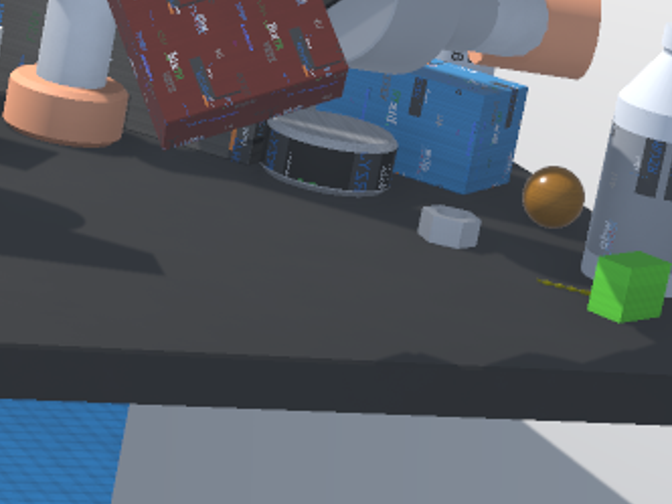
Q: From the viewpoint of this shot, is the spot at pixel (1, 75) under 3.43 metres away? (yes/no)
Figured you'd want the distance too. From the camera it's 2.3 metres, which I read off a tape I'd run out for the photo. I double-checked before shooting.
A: Yes.
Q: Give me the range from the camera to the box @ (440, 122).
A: Roughly 2.27 metres.
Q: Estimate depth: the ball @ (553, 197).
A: Roughly 2.21 metres.
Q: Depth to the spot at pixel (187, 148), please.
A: Roughly 2.25 metres.
